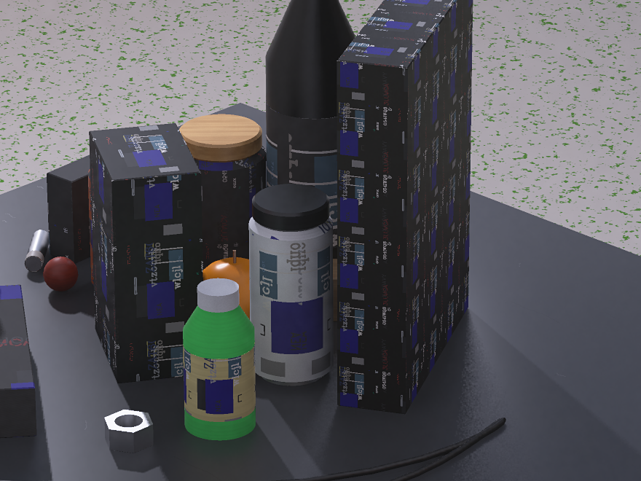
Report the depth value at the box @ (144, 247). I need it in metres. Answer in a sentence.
It's roughly 2.7 meters from the lens.

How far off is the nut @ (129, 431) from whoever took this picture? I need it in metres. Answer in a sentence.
The nut @ (129, 431) sits about 2.7 meters away.

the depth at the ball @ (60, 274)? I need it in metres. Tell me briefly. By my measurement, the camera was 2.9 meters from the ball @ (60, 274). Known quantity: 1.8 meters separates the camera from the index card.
From what you told me, 2.9 meters.

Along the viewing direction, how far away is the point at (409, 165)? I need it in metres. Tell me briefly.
2.6 meters from the camera.

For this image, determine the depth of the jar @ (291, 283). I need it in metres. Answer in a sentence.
It's 2.7 meters away.

